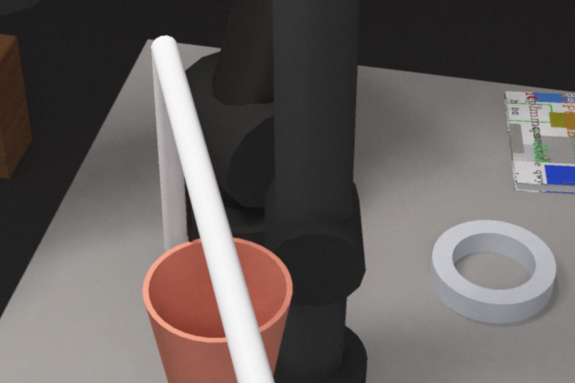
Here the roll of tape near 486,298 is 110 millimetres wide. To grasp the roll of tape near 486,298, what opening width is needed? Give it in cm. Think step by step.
Actual size = 11.0 cm, as given
No estimate is needed, so the answer is 11.0 cm.
